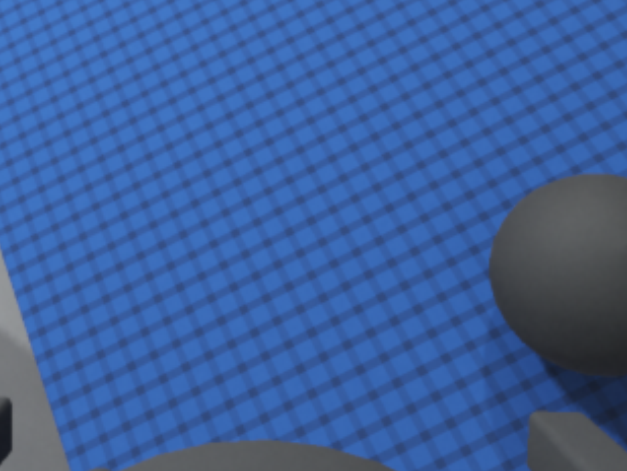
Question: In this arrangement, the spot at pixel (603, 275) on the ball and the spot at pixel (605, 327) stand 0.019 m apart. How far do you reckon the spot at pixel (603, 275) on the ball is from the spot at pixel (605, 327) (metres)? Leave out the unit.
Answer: 0.019

